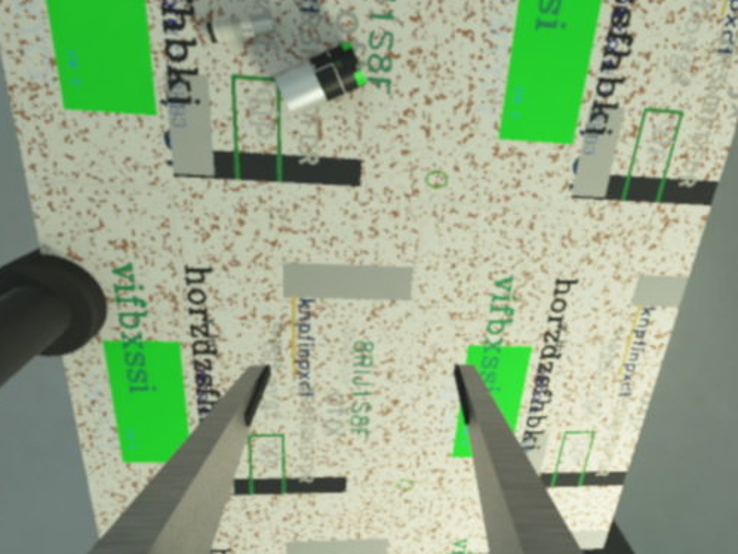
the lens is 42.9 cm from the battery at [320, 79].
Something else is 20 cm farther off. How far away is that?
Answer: 62.9 cm.
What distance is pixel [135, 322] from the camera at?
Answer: Roughly 56.4 cm.
